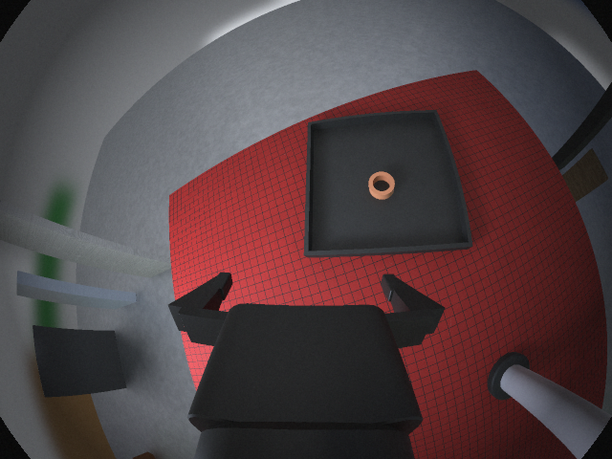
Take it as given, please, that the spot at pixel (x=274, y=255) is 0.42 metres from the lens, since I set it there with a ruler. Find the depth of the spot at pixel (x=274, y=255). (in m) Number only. 0.42
